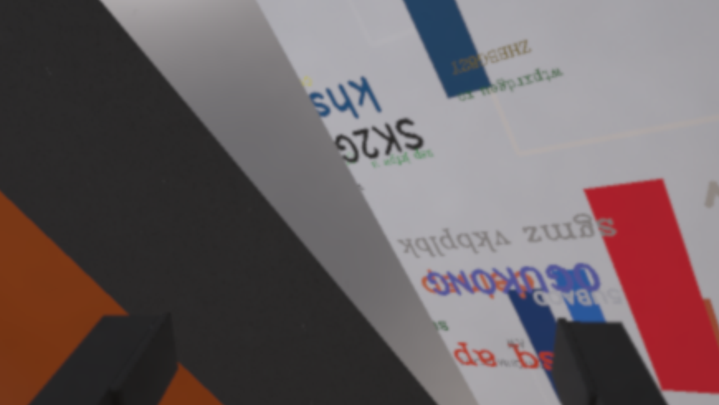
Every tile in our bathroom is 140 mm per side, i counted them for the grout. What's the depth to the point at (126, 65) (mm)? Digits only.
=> 295
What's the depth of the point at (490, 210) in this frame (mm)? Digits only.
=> 222
